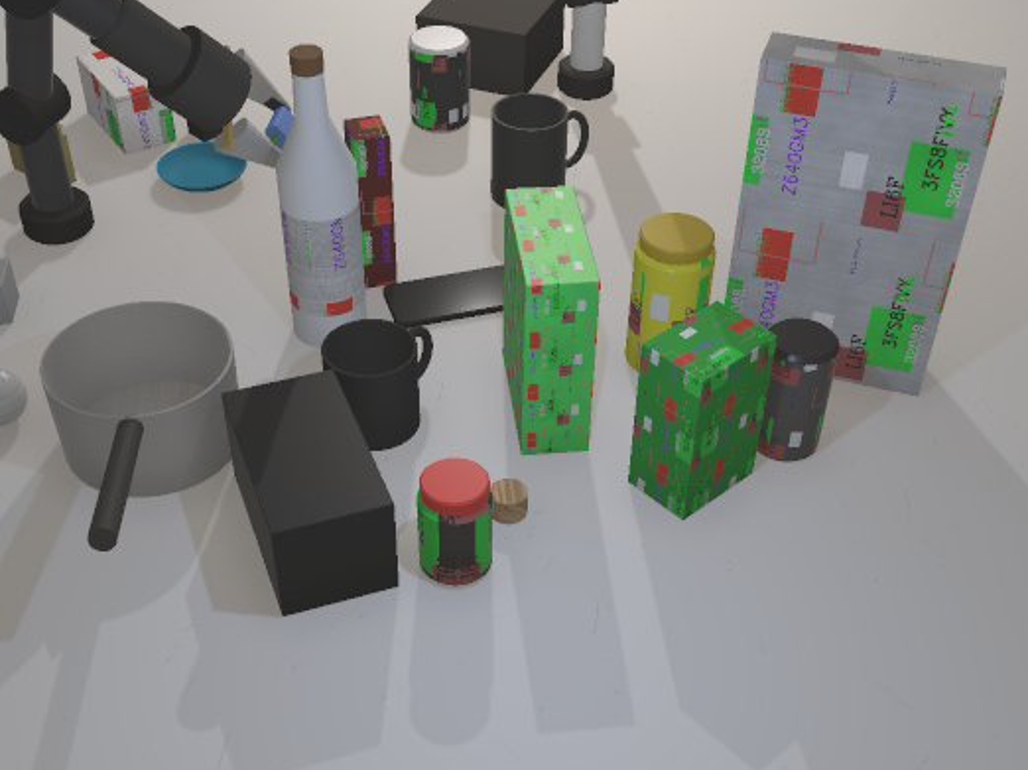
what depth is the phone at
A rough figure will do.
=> 1.5 m
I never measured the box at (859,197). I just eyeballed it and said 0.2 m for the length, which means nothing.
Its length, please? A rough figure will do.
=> 0.3 m
